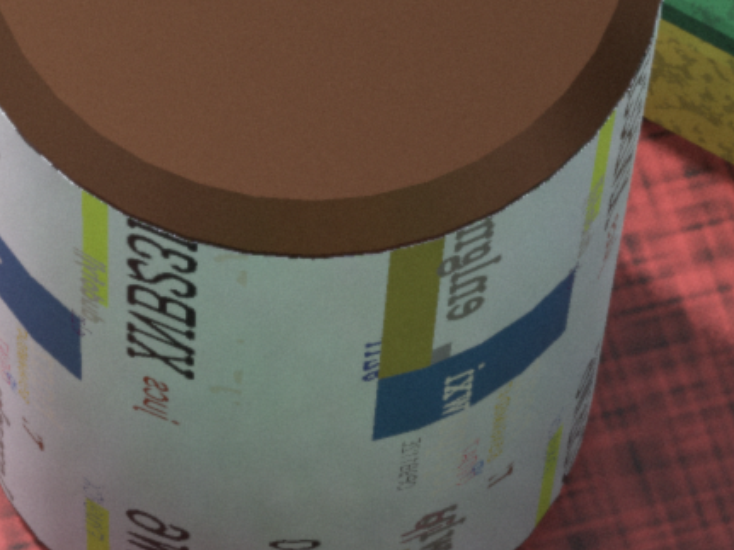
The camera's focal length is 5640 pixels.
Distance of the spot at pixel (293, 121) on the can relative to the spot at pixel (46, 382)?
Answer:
6.4 centimeters or so.
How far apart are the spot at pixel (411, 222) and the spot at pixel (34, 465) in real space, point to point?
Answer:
Somewhere around 9.1 centimeters.
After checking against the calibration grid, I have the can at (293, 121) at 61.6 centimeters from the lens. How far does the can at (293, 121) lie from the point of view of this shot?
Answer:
Based on your figure, 61.6 centimeters.
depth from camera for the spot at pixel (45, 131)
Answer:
The camera is 61.8 centimeters from the spot at pixel (45, 131).
